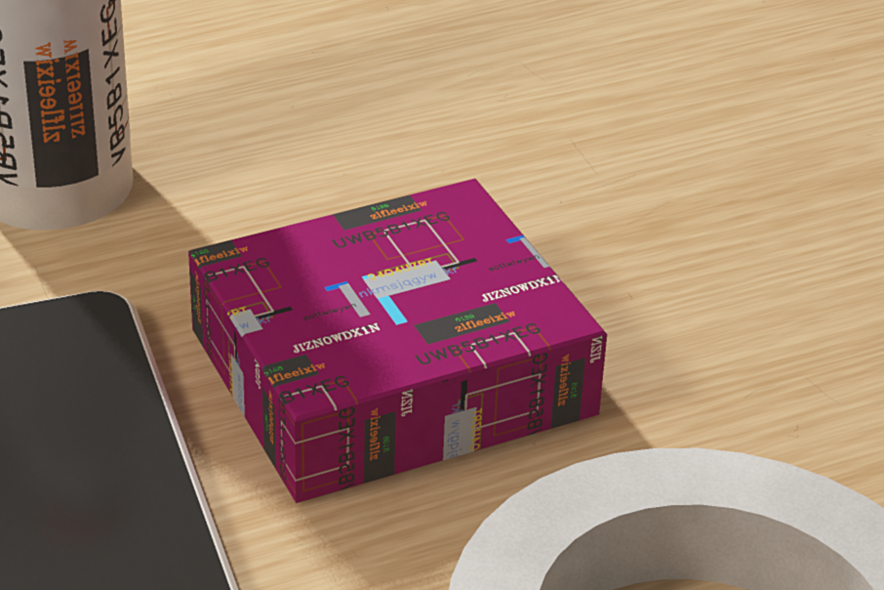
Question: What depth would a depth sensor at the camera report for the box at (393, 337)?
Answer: Roughly 526 millimeters.

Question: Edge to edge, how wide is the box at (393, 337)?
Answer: Roughly 91 millimeters.

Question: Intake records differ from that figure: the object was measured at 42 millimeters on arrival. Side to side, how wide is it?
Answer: 42 millimeters.

